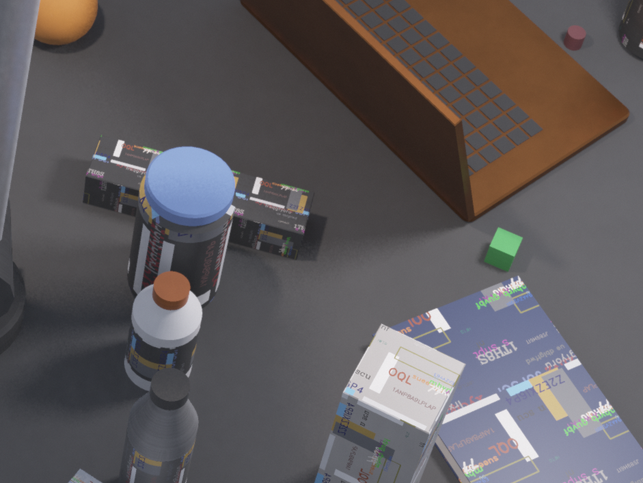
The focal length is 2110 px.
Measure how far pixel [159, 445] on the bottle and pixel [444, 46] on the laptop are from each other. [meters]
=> 0.62 meters
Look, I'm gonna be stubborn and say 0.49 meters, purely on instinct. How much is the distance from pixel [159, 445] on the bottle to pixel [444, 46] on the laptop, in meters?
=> 0.62 meters
